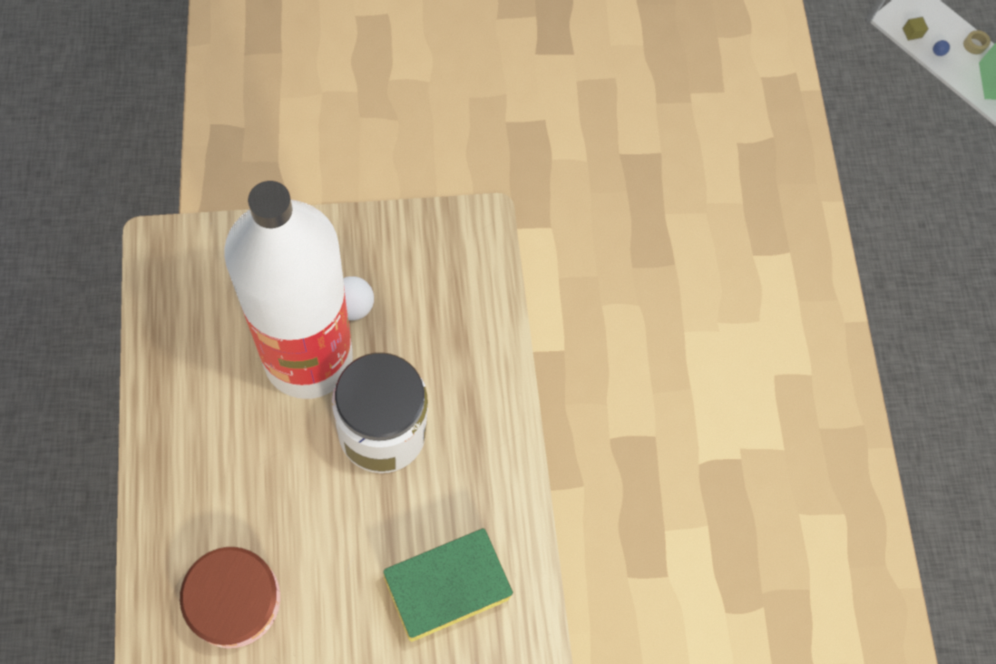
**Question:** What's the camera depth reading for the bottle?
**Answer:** 78cm

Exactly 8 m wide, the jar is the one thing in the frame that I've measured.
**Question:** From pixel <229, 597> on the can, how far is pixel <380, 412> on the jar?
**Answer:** 21cm

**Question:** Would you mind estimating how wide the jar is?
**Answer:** 8 m can't be right. It looks like about 8cm.

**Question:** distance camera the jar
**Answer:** 88cm

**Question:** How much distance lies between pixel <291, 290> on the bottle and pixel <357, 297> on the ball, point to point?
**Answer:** 22cm

